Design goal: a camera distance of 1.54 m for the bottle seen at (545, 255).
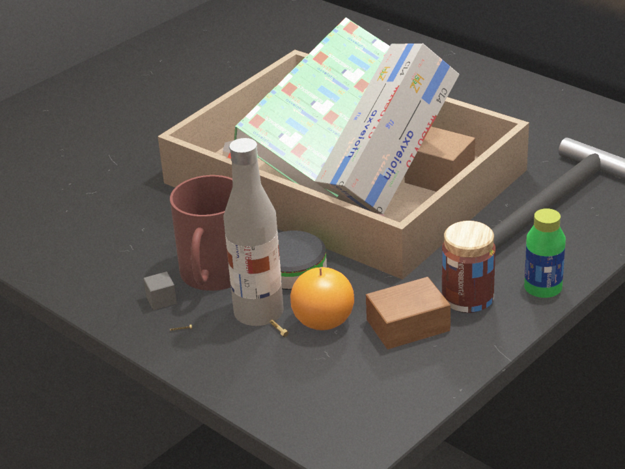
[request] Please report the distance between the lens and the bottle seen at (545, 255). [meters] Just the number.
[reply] 1.56
